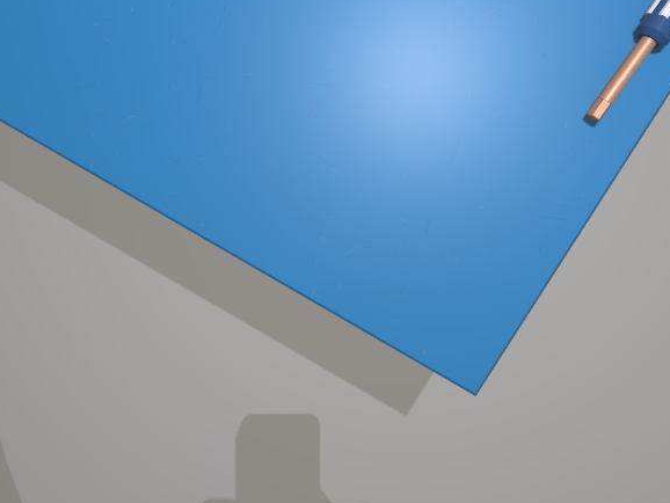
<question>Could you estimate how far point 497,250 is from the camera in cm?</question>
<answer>34</answer>
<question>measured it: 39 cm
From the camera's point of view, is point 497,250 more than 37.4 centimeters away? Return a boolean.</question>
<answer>true</answer>
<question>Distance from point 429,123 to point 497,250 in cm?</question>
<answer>9.4</answer>
